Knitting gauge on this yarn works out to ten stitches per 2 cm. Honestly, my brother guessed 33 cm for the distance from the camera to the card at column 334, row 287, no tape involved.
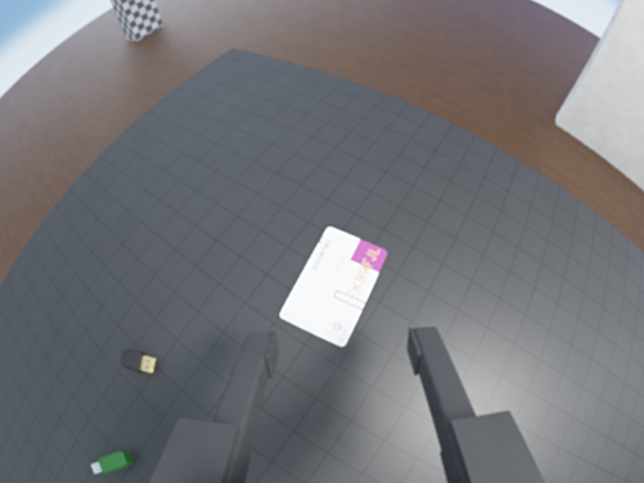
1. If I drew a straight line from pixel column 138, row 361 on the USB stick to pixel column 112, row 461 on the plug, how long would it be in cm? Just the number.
9
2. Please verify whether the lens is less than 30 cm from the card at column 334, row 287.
Yes
